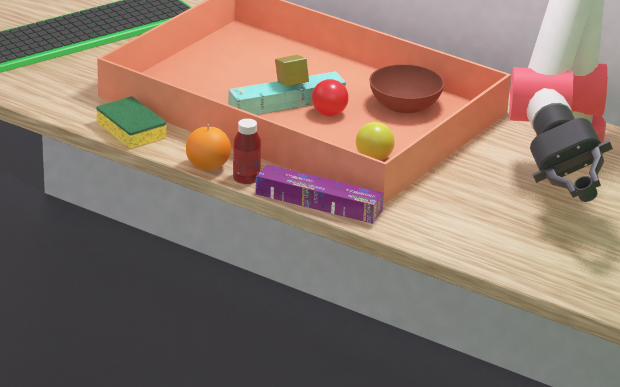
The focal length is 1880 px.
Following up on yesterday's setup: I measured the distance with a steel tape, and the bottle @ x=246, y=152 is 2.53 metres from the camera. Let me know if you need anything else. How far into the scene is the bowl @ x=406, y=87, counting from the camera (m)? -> 2.79 metres
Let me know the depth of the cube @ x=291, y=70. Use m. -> 2.71 metres
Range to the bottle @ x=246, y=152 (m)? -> 2.53 metres
